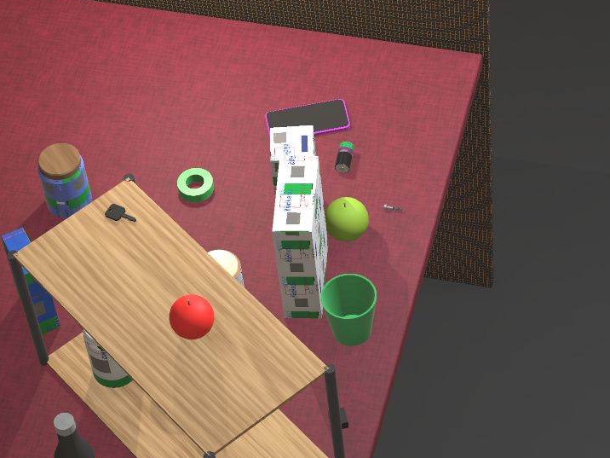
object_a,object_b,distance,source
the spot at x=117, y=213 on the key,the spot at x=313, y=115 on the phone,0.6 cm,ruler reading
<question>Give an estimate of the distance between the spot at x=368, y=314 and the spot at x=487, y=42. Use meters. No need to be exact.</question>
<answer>~0.7 metres</answer>
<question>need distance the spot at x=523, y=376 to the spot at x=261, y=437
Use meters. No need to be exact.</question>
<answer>~1 metre</answer>
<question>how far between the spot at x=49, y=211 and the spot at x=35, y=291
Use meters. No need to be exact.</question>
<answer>~0.3 metres</answer>
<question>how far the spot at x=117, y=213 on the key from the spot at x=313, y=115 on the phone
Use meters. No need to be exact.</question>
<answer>That 0.6 cm doesn't fit this picture. I'd estimate 0.6 metres.</answer>
